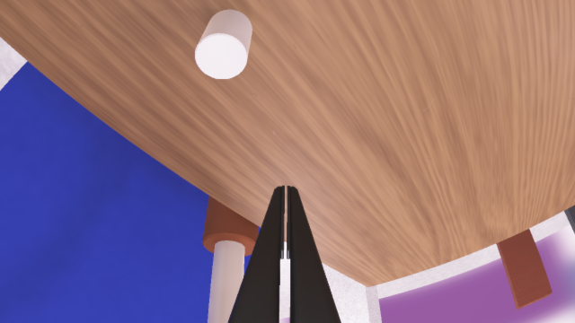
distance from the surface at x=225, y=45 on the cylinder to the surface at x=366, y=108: 15.5 centimeters
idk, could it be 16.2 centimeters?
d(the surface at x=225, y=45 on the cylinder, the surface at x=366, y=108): 15.5 centimeters
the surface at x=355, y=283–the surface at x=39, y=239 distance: 206.6 centimeters
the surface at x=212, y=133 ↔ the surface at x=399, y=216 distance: 31 centimeters
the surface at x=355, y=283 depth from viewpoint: 206.5 centimeters
